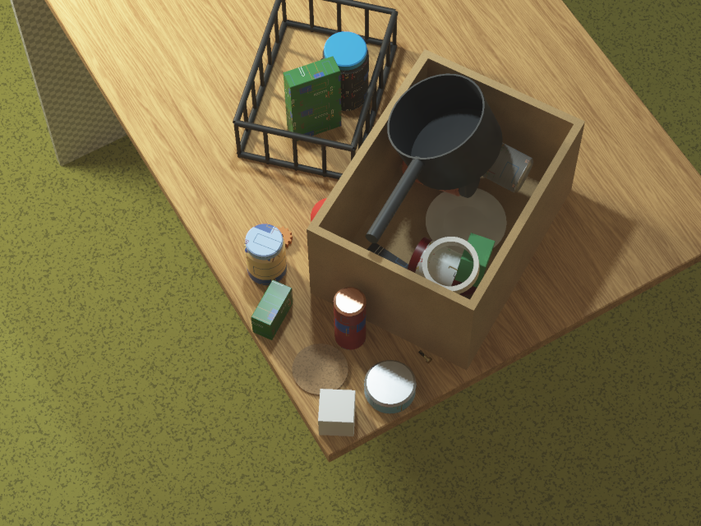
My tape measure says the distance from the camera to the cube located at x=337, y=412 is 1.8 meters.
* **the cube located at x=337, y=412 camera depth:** 1.8 meters
